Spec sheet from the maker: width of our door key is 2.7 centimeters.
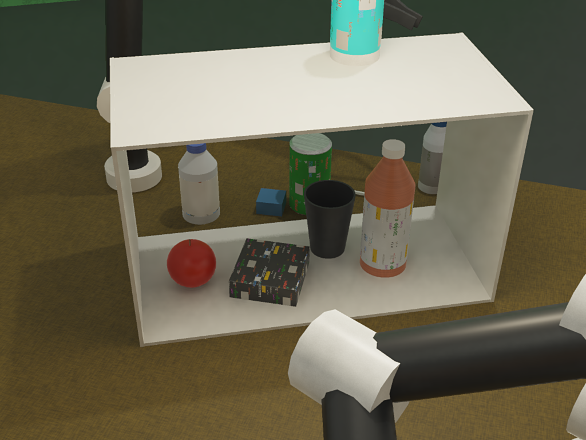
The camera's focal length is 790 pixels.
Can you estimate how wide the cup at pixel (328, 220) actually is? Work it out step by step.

Distance from the camera: about 114.4 cm
Opposite edges: (306, 214), (349, 223)
Apparent span = sqrt((349 - 306)^2 + (223 - 214)^2) = 44 px
True span = distance from the camera * apparent span / focal length = 114.4 * 44 / 790 = 6.4 cm
